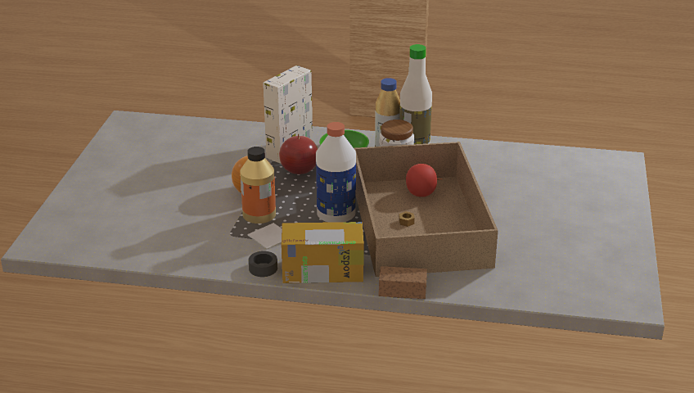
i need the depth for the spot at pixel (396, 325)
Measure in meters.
About 3.17 metres.
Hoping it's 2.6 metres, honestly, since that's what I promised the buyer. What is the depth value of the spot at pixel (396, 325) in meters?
Its depth is about 3.17 metres.
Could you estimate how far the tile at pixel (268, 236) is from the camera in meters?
Maybe 1.91 metres.
